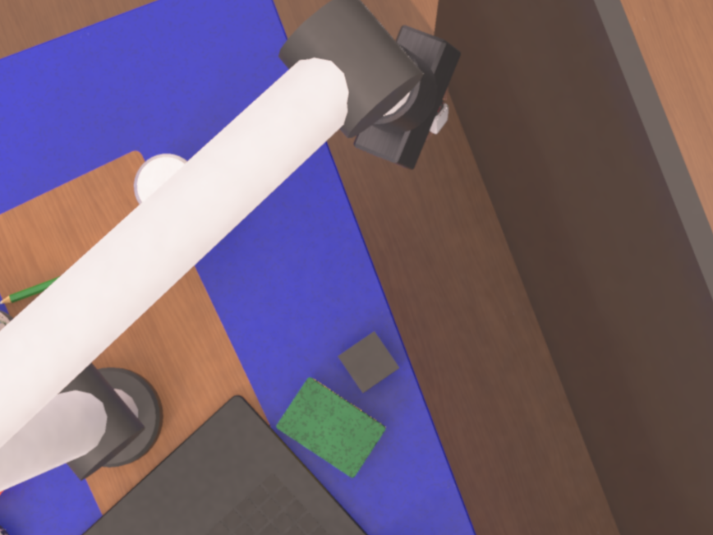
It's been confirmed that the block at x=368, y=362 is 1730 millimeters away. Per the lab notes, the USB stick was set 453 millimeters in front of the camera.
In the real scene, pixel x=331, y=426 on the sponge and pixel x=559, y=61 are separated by 453 millimeters, point to point.
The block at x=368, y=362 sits 1730 millimeters from the camera.
